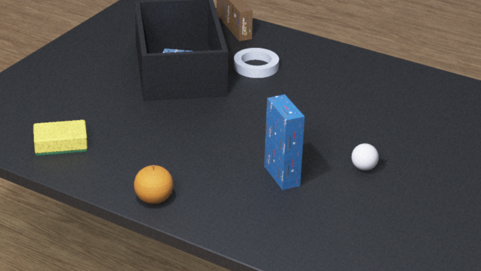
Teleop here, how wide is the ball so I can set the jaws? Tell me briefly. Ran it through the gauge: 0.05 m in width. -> 0.05 m
